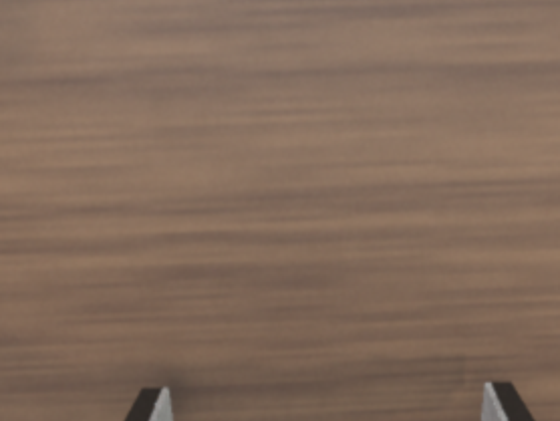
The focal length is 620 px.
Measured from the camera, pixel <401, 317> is 16.5cm away.
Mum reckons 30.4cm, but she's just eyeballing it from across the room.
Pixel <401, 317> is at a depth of 16.5cm.
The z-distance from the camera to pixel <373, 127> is 15cm.
